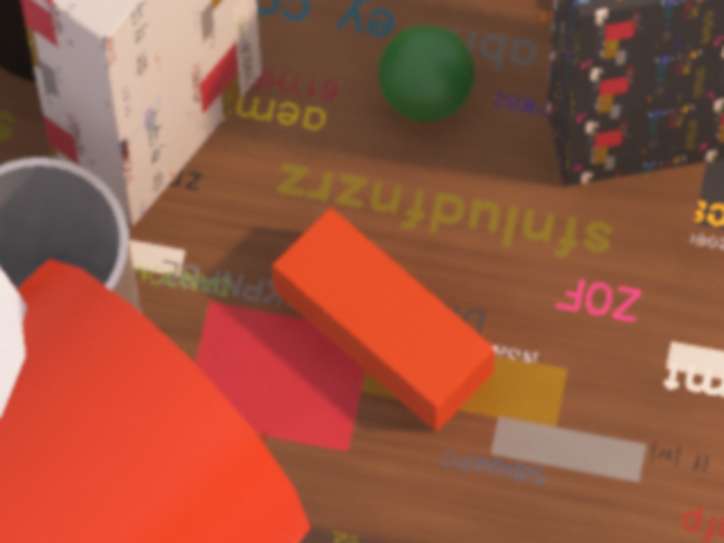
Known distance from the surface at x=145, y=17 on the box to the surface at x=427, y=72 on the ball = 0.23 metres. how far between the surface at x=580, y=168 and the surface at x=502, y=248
0.06 metres.

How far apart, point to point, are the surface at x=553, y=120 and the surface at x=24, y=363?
0.83 metres.

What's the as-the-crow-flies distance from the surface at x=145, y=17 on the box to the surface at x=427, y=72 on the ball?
0.23 metres.

